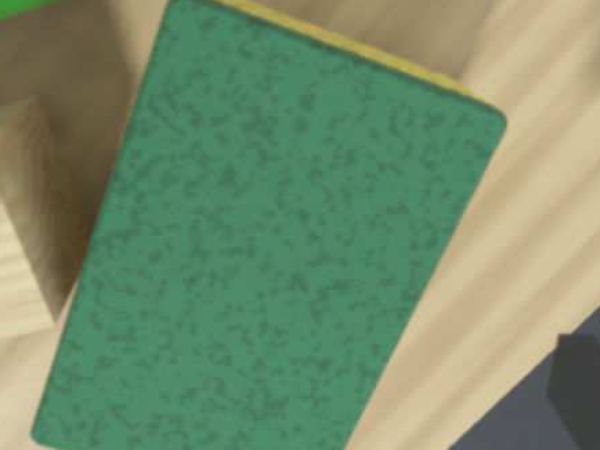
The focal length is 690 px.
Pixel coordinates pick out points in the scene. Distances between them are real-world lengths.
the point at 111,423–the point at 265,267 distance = 0.043 m
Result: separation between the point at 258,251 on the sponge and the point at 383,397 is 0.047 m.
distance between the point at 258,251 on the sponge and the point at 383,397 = 0.047 m
